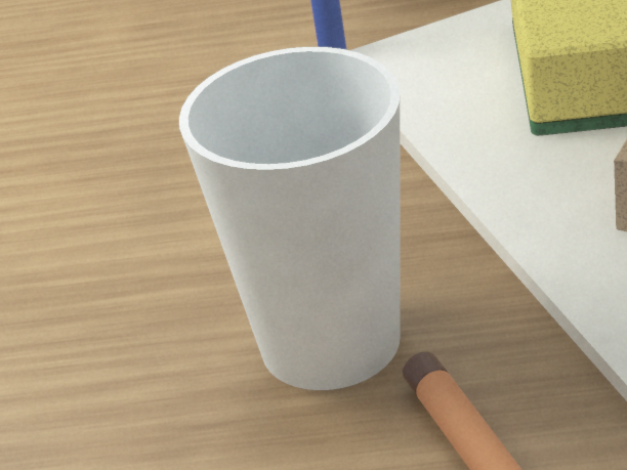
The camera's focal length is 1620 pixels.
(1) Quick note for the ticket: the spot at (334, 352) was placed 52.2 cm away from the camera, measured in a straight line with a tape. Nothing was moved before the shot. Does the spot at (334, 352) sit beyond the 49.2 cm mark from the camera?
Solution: yes
